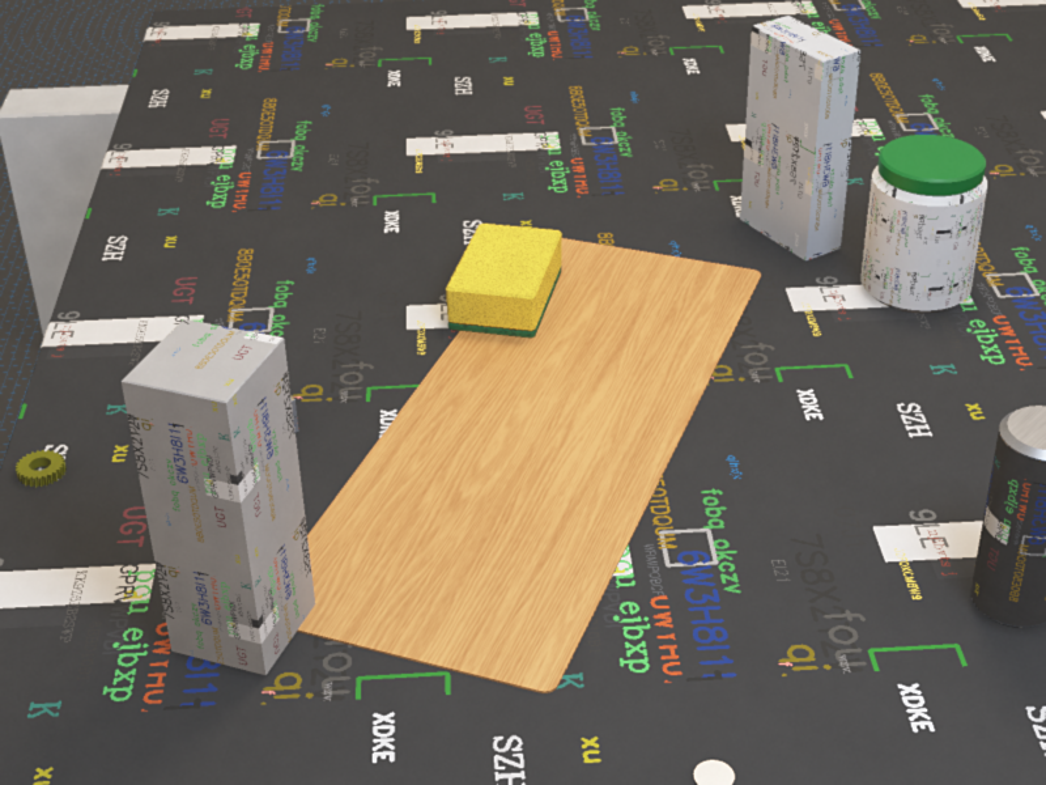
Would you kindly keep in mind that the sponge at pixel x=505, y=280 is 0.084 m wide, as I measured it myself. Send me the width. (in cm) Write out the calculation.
Physical size = 8.4 cm (your figure)
Answer: 8.4 cm
